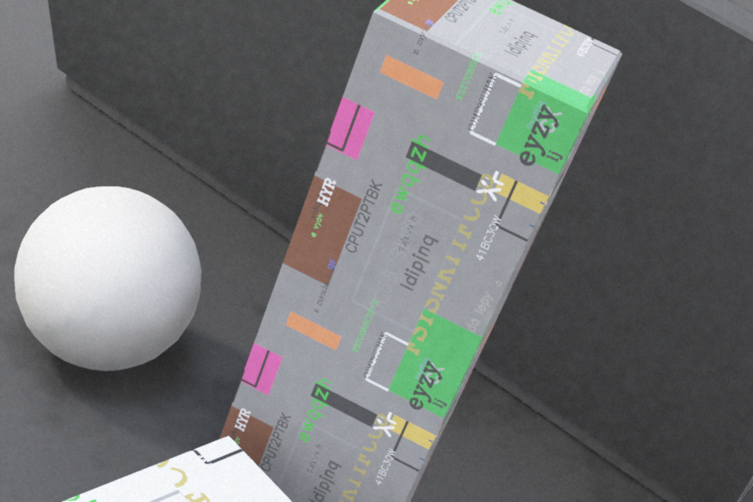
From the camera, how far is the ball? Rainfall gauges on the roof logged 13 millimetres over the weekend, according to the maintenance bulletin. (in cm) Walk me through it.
Real size ≈ 5.5 cm
Endpoints: (15, 278), (201, 278)
Size in the image = 201 - 15 = 186 px
Focal length ≈ 1430 px
Distance from the camera = focal length × real size / size in the image = 1430 × 5.5 / 186 = 42.3 cm
